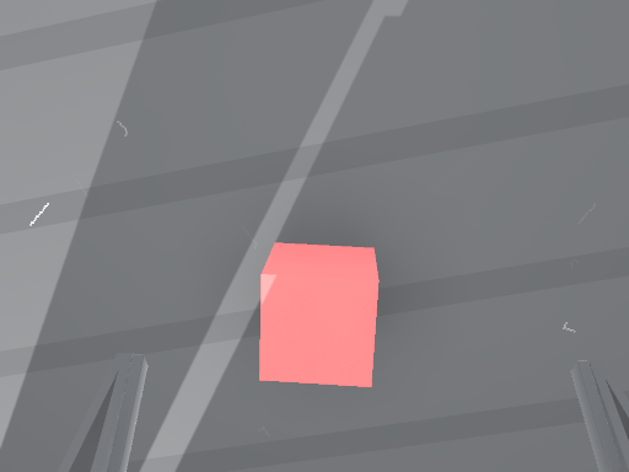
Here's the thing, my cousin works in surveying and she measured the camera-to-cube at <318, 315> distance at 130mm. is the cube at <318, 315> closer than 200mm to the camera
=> Yes
